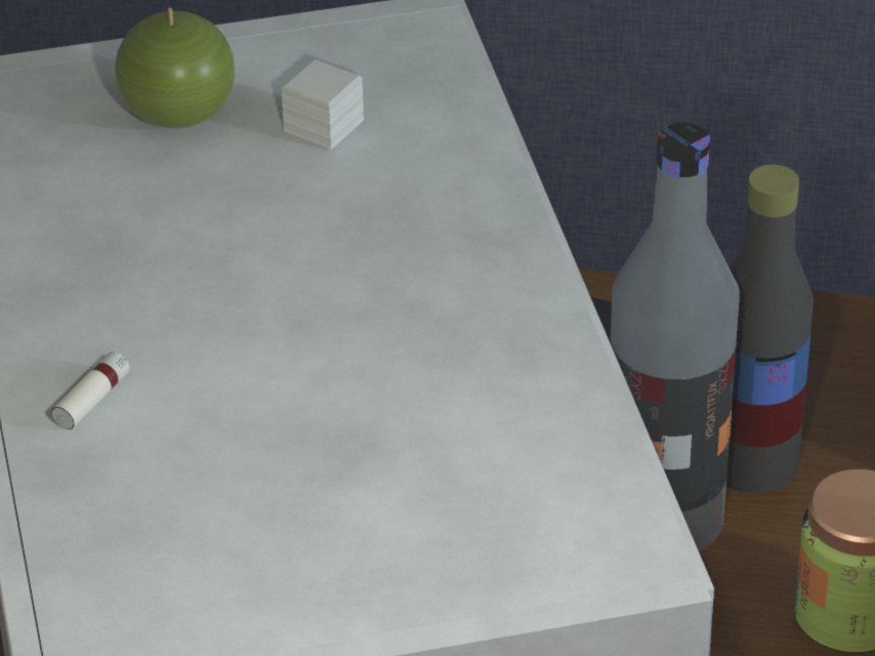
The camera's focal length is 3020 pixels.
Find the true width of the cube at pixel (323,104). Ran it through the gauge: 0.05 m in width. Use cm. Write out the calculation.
Actual size = 5.0 cm (from the question)
Answer: 5.0 cm
